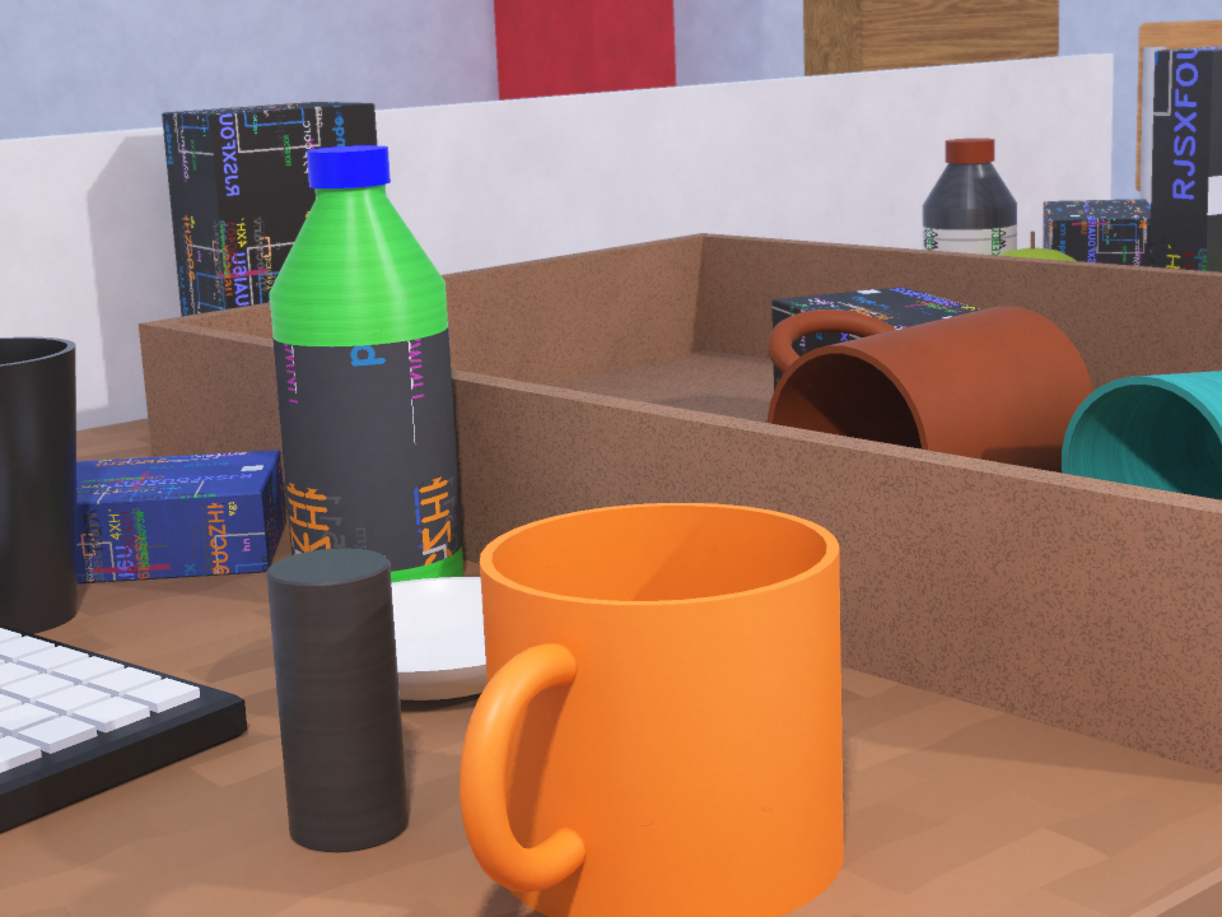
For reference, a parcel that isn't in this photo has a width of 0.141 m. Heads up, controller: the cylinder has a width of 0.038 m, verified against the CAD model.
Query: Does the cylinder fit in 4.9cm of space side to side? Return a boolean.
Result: true
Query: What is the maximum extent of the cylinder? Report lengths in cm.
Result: 9.6cm
